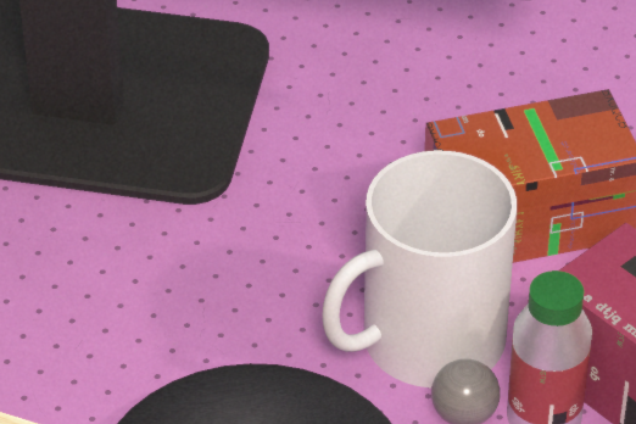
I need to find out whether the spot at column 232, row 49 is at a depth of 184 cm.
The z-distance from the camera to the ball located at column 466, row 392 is 144 cm.
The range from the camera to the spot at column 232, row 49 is 169 cm.
